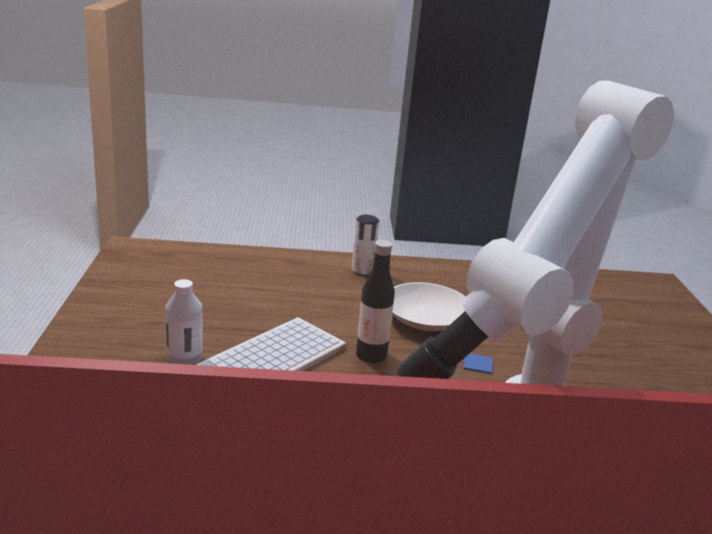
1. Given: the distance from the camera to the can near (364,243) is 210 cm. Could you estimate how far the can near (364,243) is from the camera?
210 cm
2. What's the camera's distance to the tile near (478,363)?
175.6 cm
